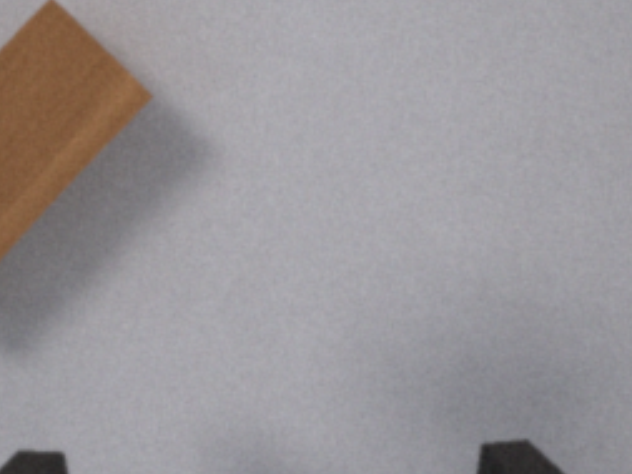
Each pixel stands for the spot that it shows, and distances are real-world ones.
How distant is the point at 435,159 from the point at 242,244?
53 mm
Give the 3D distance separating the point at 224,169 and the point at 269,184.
11 mm
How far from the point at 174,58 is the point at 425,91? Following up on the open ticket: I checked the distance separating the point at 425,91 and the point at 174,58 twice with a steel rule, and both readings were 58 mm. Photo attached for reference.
58 mm
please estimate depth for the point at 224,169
142 mm
